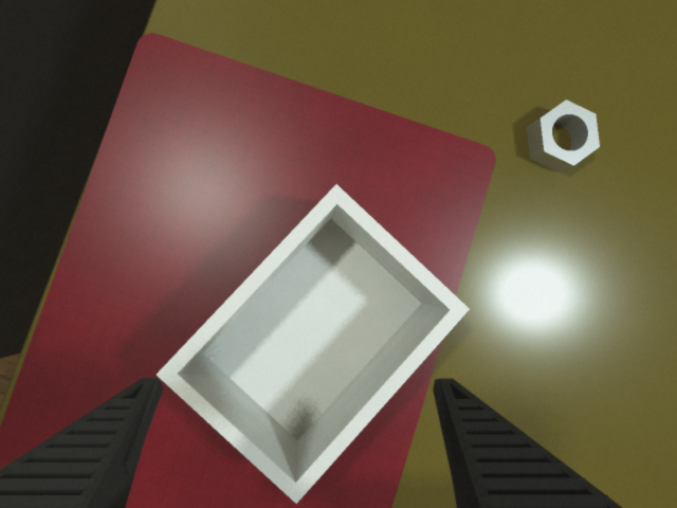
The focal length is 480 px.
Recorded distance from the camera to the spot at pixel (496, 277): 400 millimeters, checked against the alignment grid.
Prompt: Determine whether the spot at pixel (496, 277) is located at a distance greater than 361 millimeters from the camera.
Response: yes

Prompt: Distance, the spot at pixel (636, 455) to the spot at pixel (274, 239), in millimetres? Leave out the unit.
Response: 348

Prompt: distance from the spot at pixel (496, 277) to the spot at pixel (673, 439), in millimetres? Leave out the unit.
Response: 201

